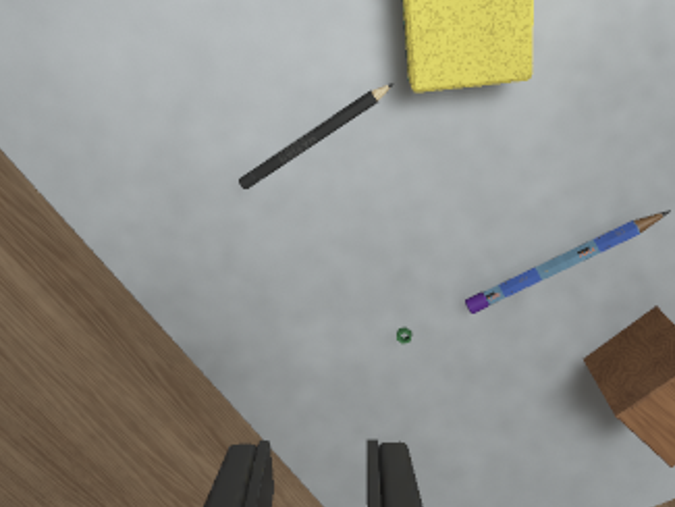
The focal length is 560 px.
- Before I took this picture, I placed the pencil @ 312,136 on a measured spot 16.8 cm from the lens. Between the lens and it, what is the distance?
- 16.8 cm
